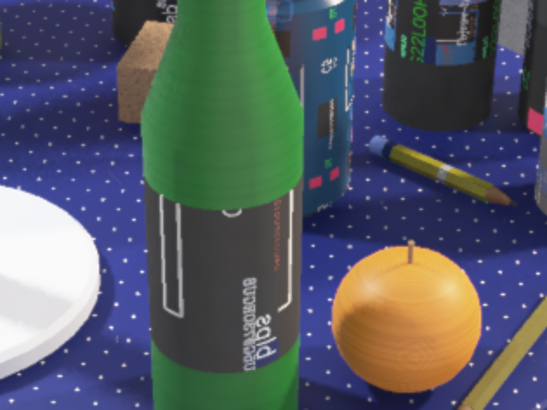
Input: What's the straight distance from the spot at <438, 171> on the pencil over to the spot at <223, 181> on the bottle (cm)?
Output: 25.8 cm
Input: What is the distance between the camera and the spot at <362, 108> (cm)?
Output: 88.4 cm
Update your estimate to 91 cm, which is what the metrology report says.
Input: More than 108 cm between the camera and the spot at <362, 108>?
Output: Nope
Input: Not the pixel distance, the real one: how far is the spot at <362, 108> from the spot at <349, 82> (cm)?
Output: 12 cm
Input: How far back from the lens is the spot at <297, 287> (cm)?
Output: 64.7 cm
